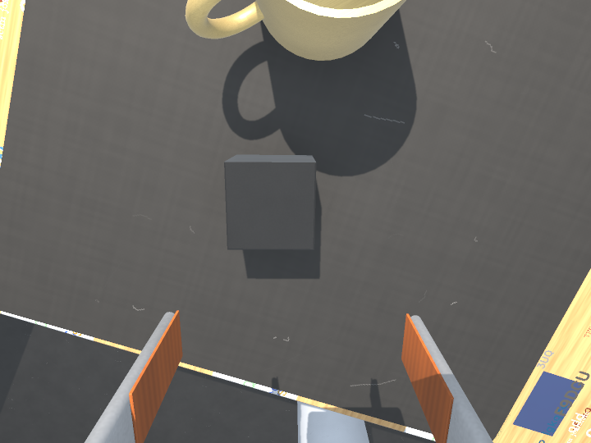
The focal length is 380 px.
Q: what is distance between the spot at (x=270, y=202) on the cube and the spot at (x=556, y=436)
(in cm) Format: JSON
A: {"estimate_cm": 32.6}
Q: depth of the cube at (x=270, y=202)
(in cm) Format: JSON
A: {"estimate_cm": 22.2}
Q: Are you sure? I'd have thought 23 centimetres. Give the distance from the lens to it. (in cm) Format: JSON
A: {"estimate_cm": 22.2}
